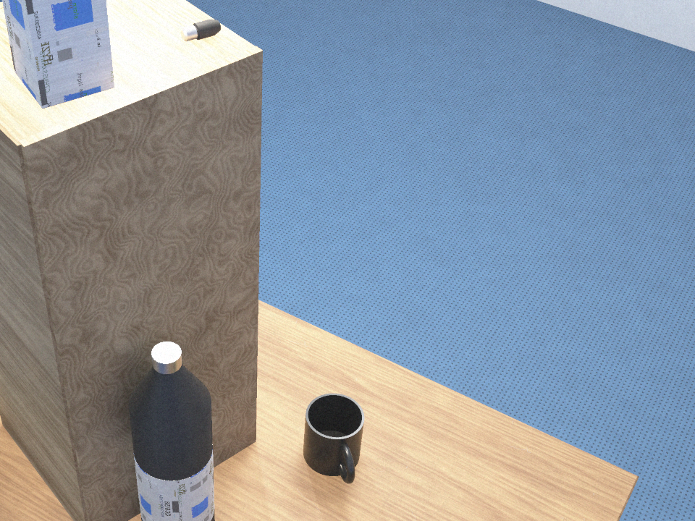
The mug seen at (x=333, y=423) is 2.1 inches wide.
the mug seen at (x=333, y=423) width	2.1 inches
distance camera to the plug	28.5 inches
